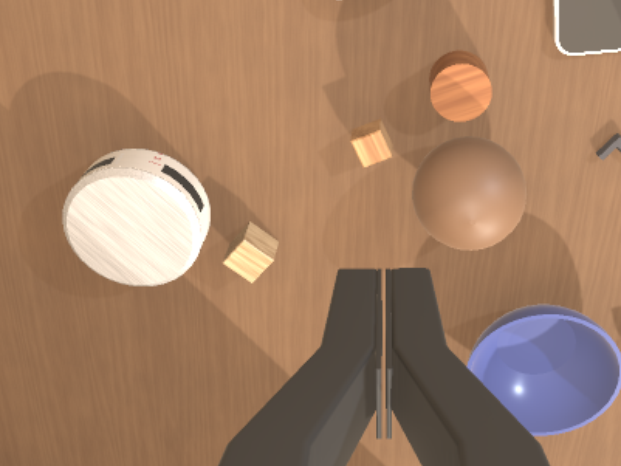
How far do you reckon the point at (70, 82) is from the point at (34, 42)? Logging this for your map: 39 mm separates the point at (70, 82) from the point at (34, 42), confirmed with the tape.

39 mm

